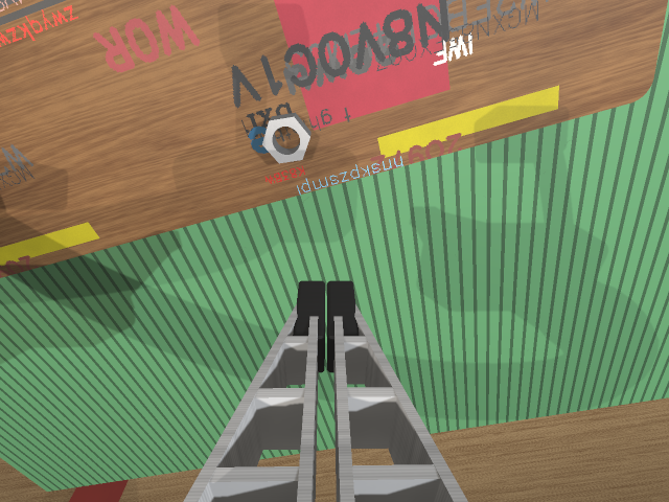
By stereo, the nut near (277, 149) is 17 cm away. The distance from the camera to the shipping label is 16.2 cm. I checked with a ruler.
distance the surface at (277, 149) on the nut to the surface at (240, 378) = 18.4 cm.
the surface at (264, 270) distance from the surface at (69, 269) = 11.9 cm.
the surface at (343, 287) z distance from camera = 7.6 cm.
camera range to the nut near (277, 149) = 17 cm.
